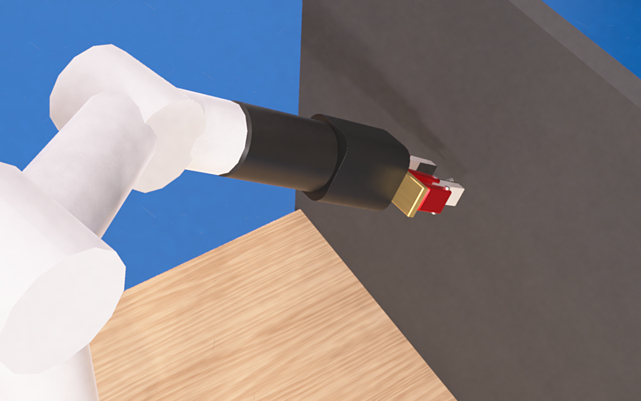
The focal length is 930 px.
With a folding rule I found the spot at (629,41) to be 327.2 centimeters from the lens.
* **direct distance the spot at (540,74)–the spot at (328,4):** 31.8 centimeters
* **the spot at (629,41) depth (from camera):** 327.2 centimeters
